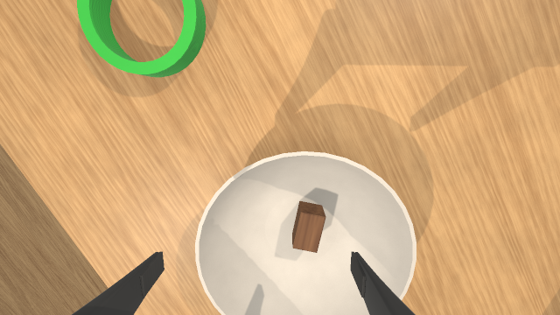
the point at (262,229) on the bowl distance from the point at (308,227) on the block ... 55 millimeters
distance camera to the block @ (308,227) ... 225 millimeters
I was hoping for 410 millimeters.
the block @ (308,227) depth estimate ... 225 millimeters
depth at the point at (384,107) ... 233 millimeters
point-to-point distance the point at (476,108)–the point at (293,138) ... 168 millimeters
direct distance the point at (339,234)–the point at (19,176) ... 1637 millimeters
